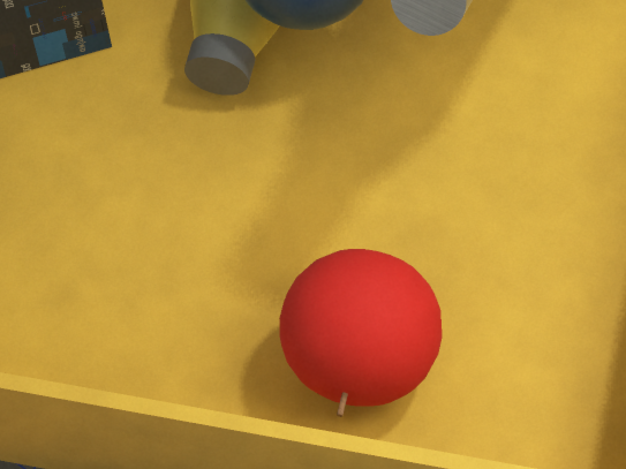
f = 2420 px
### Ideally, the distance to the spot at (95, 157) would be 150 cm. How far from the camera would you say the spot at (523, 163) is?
109.6 cm

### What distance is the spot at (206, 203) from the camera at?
109.3 cm

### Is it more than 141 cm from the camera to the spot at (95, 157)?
no

